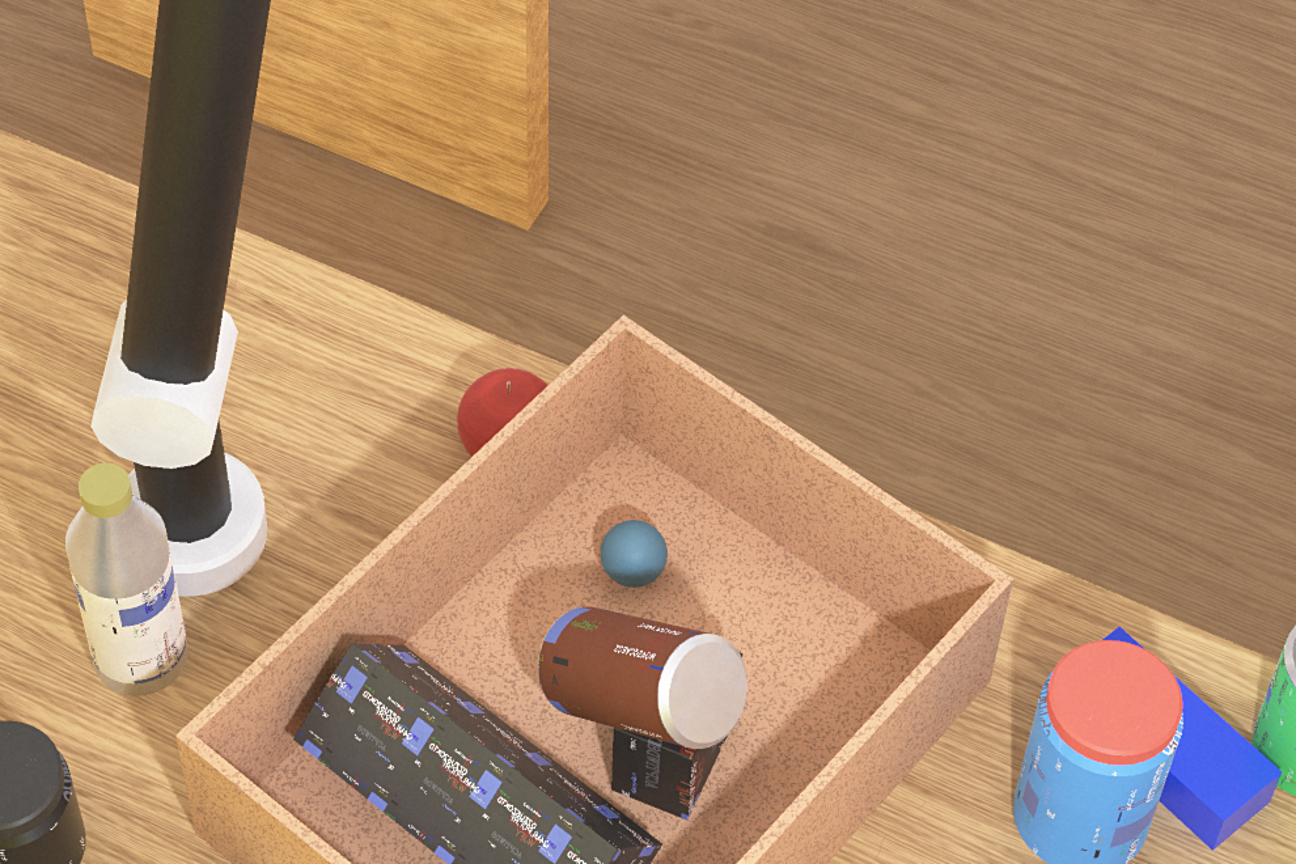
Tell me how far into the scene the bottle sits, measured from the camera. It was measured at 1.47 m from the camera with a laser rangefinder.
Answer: 1.47 m
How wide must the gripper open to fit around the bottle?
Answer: 0.05 m
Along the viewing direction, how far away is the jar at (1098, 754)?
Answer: 1.39 m
